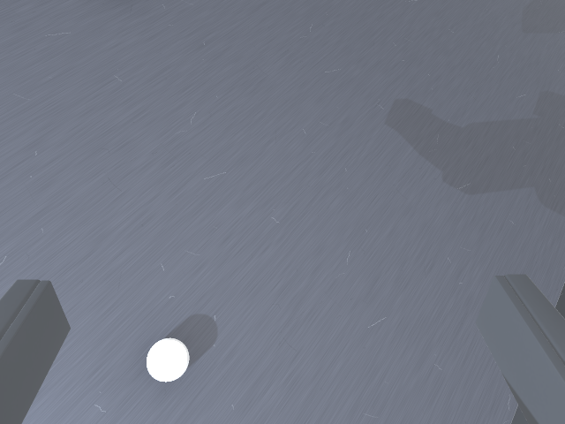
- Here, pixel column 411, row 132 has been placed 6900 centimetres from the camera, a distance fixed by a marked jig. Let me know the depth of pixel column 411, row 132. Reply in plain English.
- Roughly 44 centimetres. The 6900 centimetres figure must have the wrong number or unit.
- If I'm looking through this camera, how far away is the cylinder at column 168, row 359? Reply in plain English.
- About 26.8 centimetres.
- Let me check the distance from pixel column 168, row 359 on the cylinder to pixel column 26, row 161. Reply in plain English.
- Just about 18.6 centimetres.
